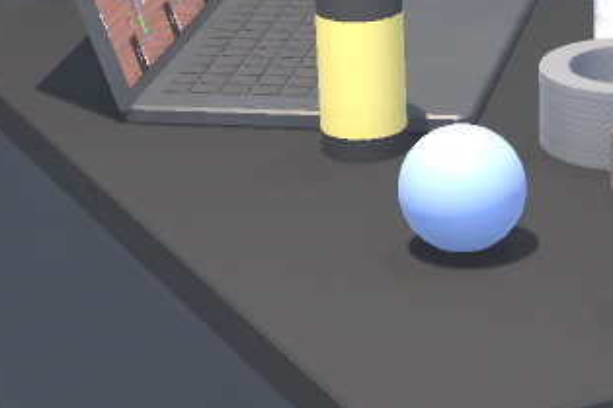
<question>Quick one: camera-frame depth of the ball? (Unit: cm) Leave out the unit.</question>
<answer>137</answer>
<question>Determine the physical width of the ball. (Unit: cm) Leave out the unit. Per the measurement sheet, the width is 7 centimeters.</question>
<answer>7</answer>
